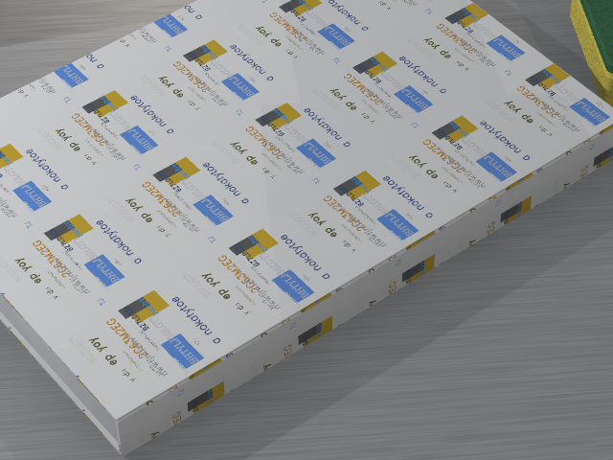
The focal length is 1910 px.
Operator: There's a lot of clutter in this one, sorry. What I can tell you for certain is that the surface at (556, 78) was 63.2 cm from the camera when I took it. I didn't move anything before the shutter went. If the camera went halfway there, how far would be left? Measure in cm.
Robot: That comes to 31.6 cm.
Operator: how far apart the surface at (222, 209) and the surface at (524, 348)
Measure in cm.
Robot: As the crow flies, the surface at (222, 209) to the surface at (524, 348) is 10.2 cm.
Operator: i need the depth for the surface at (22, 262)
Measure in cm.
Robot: In camera coordinates, the surface at (22, 262) has a depth of 57.8 cm.
